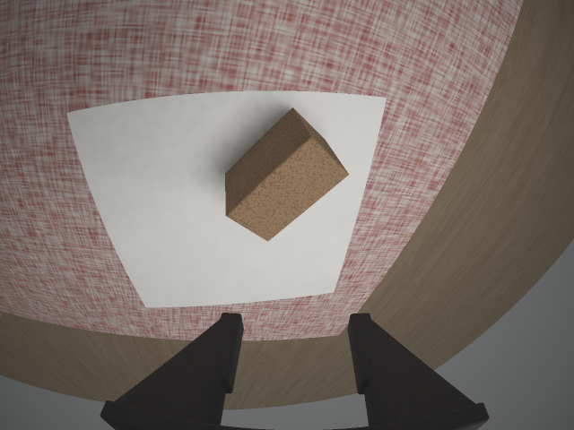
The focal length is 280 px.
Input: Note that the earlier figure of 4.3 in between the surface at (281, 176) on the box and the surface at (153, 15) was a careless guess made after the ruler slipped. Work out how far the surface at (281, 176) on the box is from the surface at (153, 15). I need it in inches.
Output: 6.3 in
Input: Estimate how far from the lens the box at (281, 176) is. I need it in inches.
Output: 7.8 in
